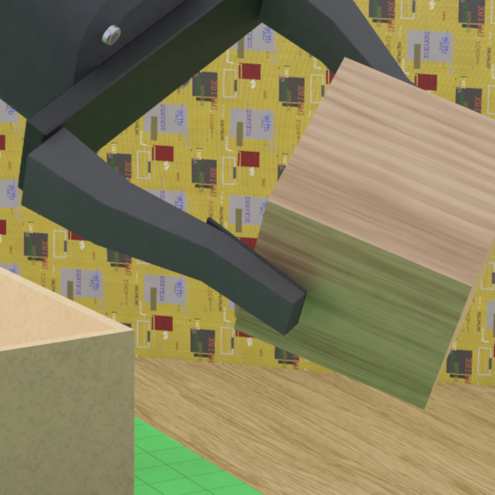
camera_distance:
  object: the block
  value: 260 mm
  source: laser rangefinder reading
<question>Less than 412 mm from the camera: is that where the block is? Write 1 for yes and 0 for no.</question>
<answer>1</answer>
